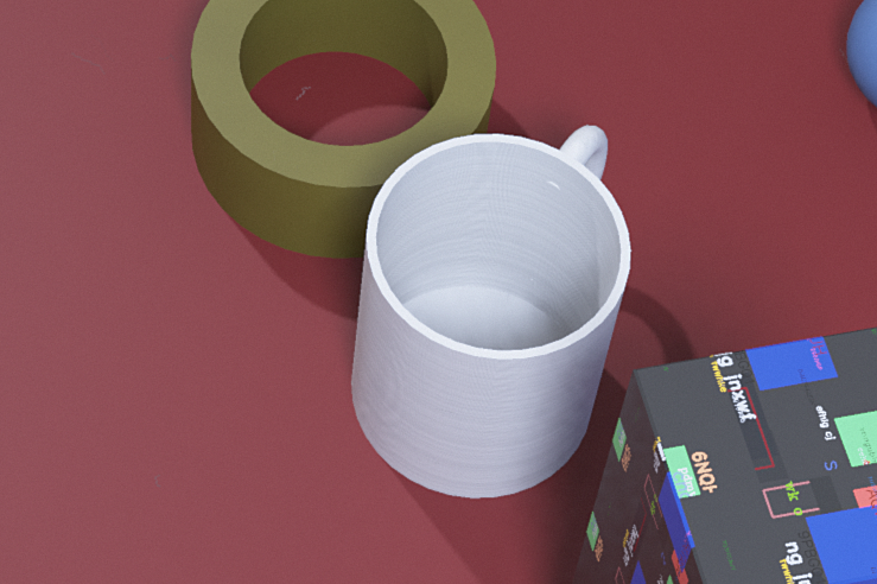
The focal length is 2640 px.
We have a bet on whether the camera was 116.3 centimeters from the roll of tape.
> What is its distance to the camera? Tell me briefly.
About 100.2 centimeters from the camera.
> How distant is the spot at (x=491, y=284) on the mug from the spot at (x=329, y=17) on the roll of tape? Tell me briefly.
Roughly 12.3 centimeters in a straight line.
